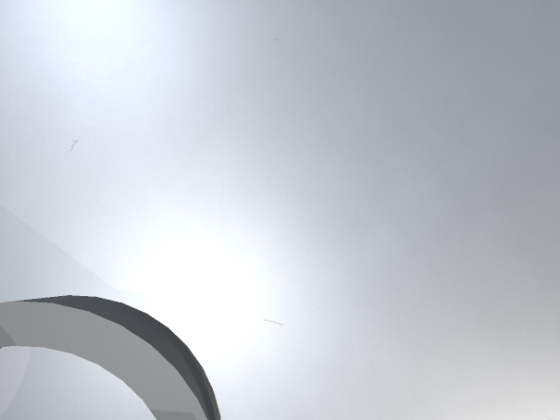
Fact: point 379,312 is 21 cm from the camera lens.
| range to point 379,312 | 21 cm |
